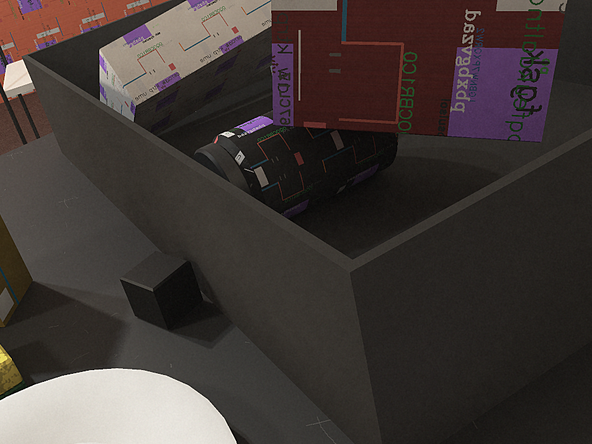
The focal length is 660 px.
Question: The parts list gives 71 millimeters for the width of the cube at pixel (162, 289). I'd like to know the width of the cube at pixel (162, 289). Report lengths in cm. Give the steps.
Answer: Physical size = 7.1 cm, as given
There's nothing to calculate: the width is 7.1 cm.
